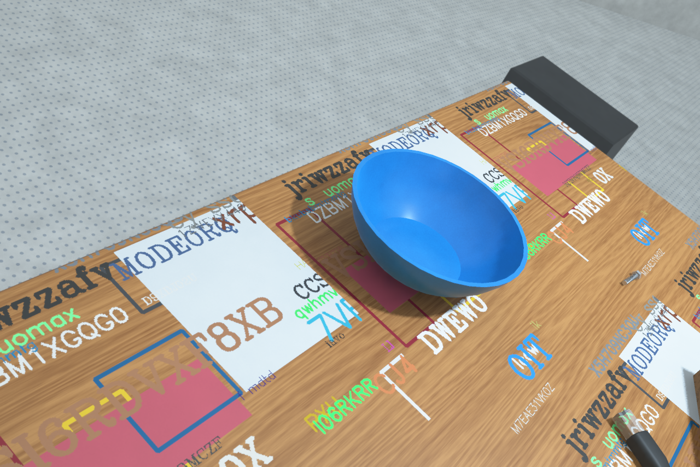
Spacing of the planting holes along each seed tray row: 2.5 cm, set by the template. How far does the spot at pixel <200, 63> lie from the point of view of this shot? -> approximately 169.3 cm
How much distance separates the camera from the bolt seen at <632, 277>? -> approximately 56.3 cm
